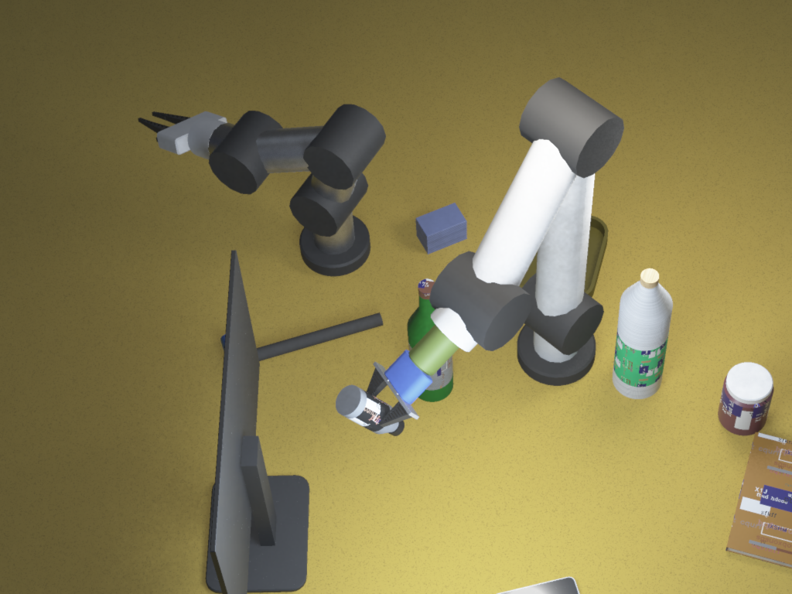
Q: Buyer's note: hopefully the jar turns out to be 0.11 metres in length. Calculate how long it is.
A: I'd put the jar at 0.13 metres.
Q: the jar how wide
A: About 0.08 metres across.
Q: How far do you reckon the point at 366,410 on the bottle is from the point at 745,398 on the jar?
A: That's roughly 0.69 metres.
